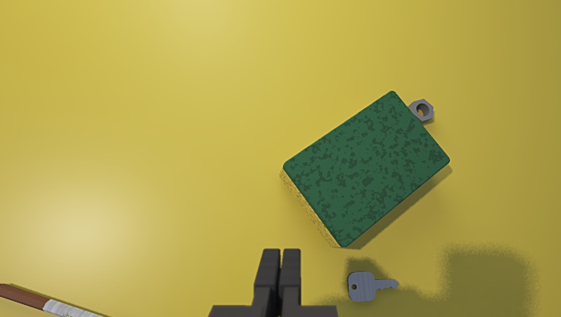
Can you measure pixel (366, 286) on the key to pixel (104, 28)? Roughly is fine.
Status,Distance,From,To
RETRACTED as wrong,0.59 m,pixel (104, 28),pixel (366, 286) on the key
0.3 m
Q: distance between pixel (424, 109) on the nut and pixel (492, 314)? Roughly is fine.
0.18 m
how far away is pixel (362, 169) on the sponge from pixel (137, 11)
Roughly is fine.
0.23 m
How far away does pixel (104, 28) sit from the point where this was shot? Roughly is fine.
0.27 m
